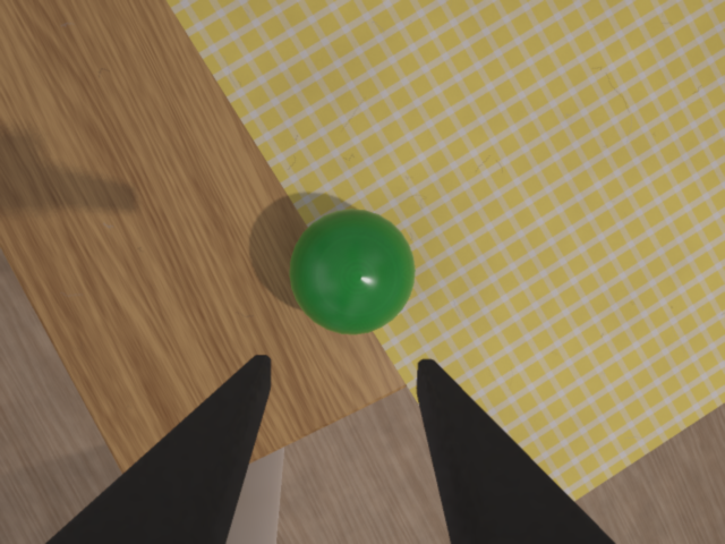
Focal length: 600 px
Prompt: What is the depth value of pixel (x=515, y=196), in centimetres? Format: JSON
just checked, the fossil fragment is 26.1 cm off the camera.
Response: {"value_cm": 30.5}

